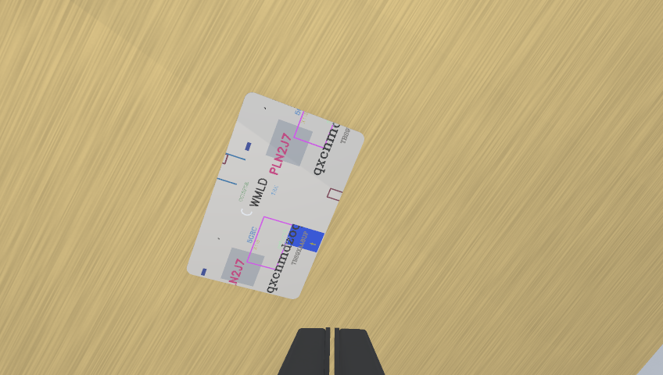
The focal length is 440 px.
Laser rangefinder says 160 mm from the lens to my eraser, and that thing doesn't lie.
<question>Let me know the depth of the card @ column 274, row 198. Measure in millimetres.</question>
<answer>194</answer>
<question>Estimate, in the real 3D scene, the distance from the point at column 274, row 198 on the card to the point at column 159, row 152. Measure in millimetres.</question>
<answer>50</answer>
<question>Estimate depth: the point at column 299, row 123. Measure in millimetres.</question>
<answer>185</answer>
